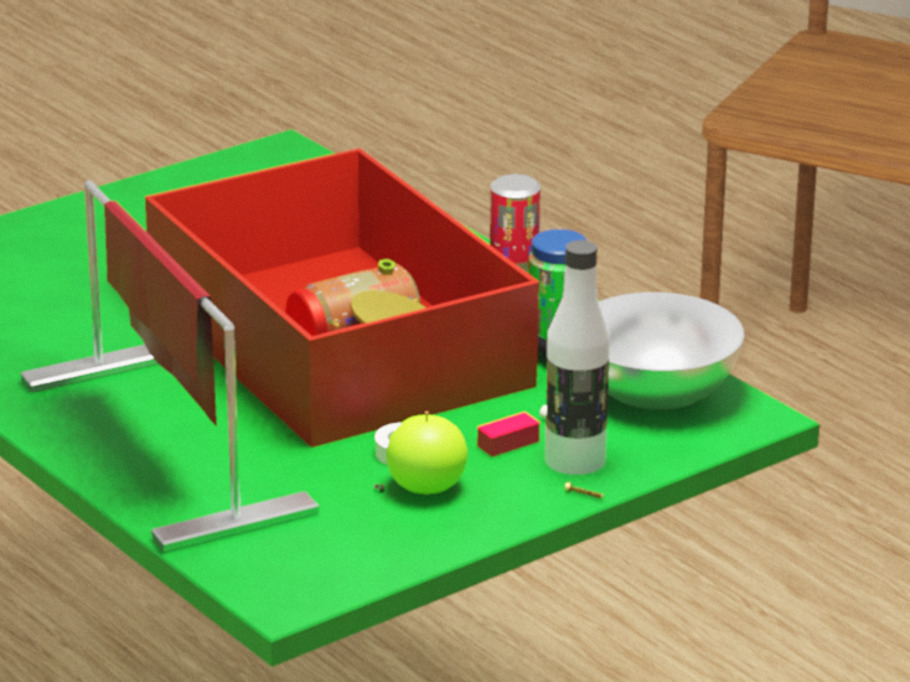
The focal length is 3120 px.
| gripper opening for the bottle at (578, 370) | 0.2 feet |
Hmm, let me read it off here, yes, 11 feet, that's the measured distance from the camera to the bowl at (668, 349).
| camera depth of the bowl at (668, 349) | 11 feet |
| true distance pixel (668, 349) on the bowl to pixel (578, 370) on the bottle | 0.9 feet |
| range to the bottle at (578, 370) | 10.2 feet |
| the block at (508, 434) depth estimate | 10.5 feet |
